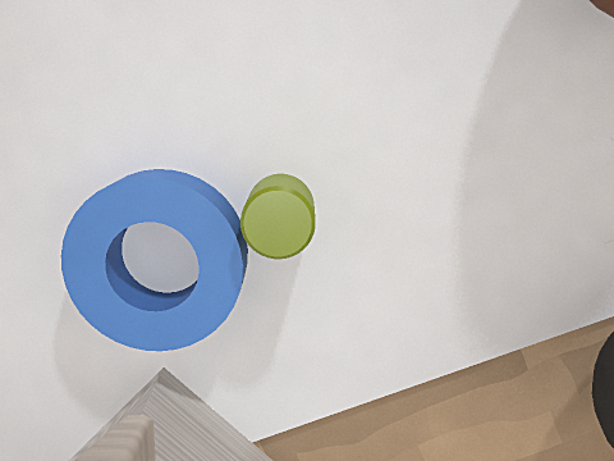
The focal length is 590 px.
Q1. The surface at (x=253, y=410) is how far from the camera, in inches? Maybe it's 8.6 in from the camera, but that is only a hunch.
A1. 9.3 in

